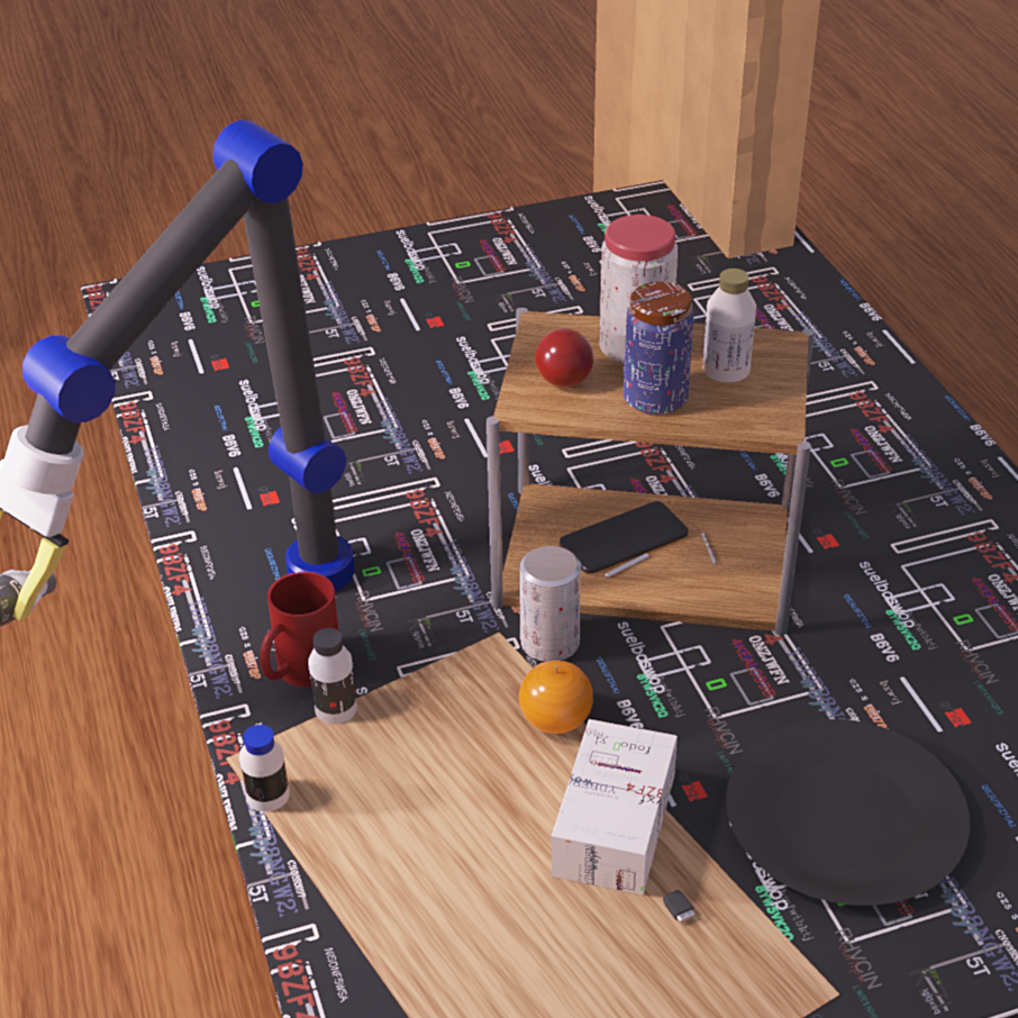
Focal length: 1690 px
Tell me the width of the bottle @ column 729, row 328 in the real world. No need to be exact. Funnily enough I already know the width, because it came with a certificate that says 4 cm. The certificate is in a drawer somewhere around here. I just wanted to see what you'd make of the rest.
4 cm
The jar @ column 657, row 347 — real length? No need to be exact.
11 cm
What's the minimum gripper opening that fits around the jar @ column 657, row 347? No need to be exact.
5 cm
